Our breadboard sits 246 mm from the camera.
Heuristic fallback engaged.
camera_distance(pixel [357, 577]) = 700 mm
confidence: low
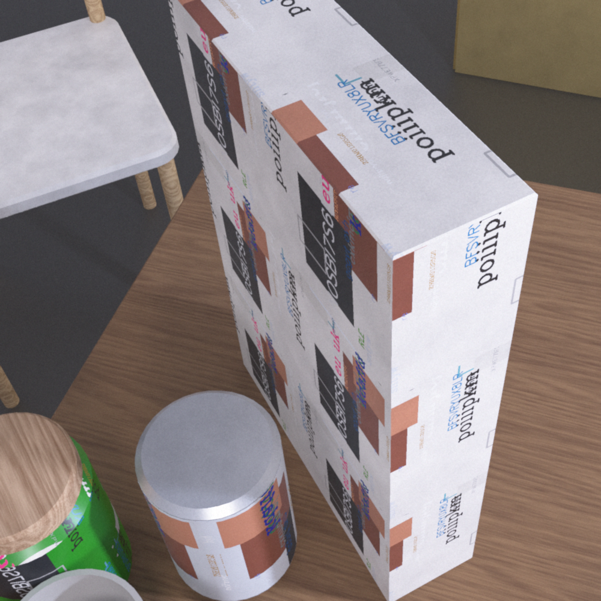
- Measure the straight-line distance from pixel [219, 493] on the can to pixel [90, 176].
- 976 mm
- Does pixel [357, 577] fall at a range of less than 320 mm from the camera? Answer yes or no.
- No
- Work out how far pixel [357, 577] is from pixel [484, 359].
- 211 mm
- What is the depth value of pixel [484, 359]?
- 353 mm
